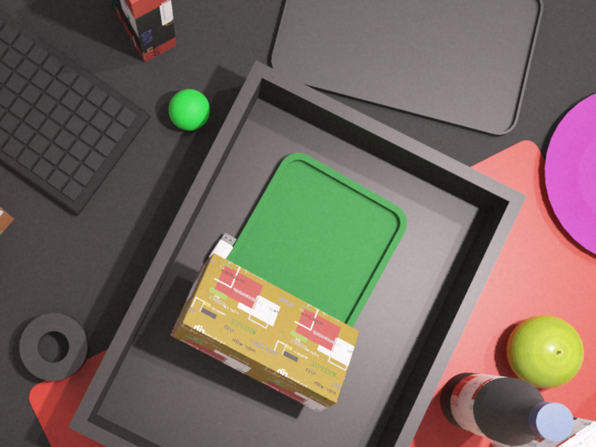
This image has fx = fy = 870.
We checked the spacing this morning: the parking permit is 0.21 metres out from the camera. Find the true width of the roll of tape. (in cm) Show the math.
Distance from the camera ≈ 88.7 cm
Edges: (19, 347), (89, 347)
Size in the image = 89 - 19 = 70 px
Real size = distance from the camera × size in the image / focal length = 88.7 × 70 / 870 = 7.1 cm
